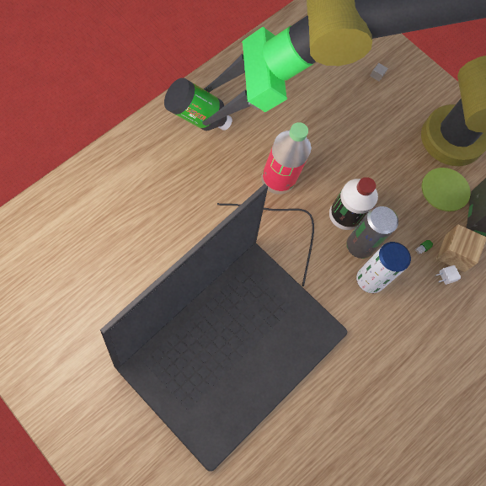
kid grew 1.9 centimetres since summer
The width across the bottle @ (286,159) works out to 6.2 centimetres.
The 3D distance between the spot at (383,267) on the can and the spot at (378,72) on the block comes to 47.8 centimetres.
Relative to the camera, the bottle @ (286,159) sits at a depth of 118.8 centimetres.
